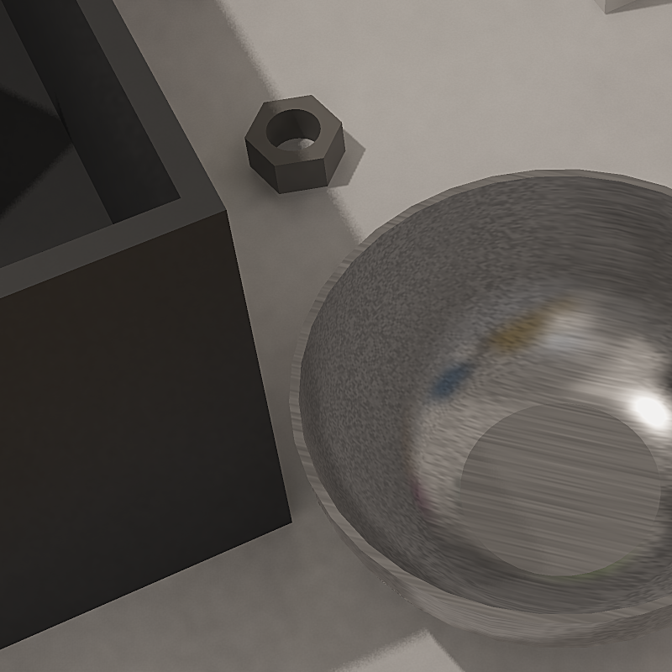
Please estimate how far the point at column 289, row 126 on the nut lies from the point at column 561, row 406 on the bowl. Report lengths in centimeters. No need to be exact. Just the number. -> 16
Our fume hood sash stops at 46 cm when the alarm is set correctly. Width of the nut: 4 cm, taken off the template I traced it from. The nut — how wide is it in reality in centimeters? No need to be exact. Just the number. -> 4
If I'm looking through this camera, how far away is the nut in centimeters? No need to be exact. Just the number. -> 85
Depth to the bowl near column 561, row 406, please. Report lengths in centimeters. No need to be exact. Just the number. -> 78
